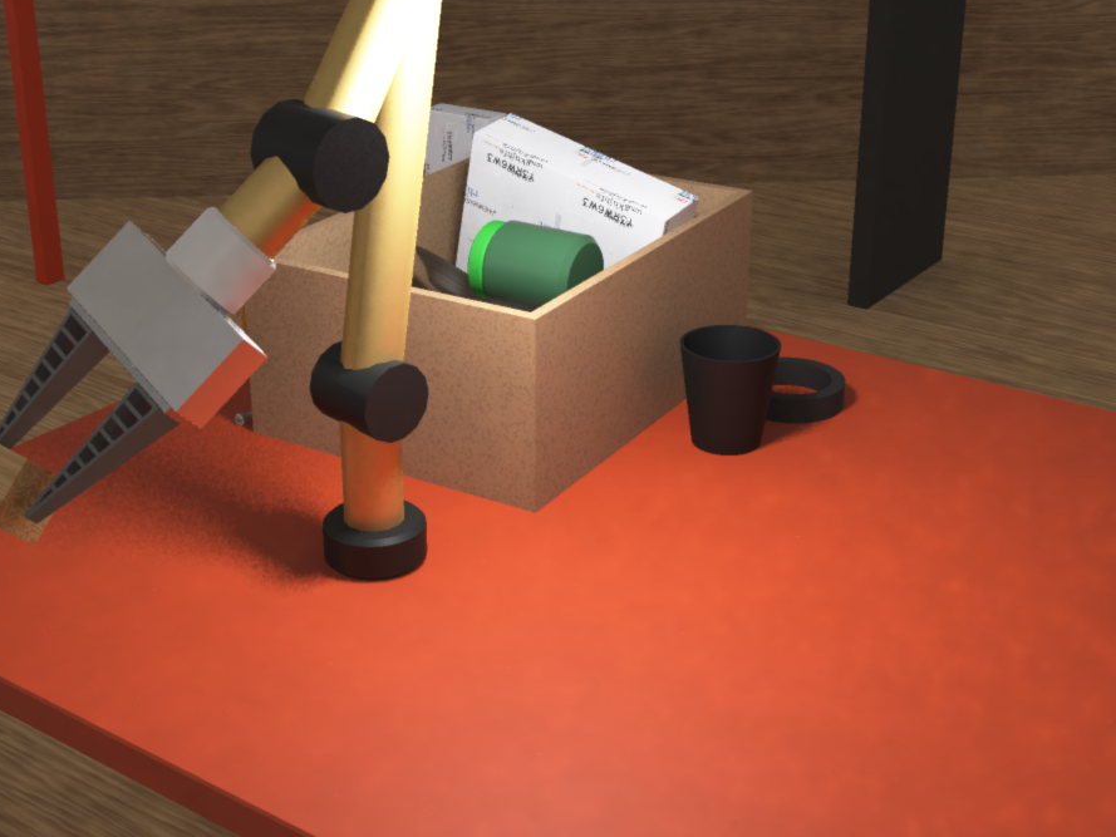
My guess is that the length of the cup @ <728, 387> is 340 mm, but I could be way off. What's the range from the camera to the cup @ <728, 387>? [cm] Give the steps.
Real span ≈ 11.9 cm
Endpoints: (730, 325), (730, 454)
Span in the image = 454 - 325 = 129 px
Focal length ≈ 1710 px
Distance = focal length × real span / span in the image = 1710 × 11.9 / 129 = 157.7 cm
